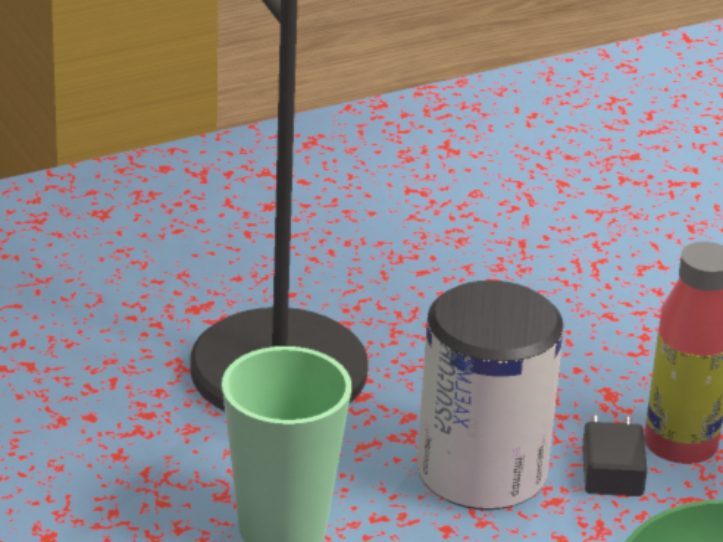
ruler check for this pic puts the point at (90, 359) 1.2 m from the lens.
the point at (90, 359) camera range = 1.2 m.
